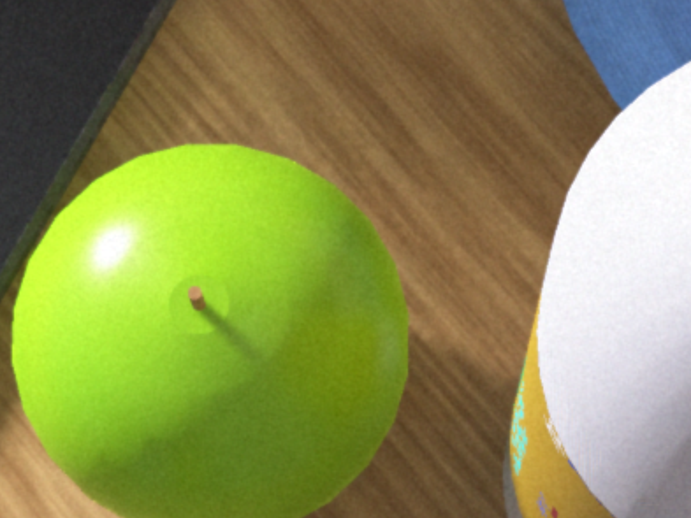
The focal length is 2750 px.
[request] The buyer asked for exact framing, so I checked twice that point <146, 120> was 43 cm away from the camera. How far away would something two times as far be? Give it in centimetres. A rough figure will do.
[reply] 86 cm
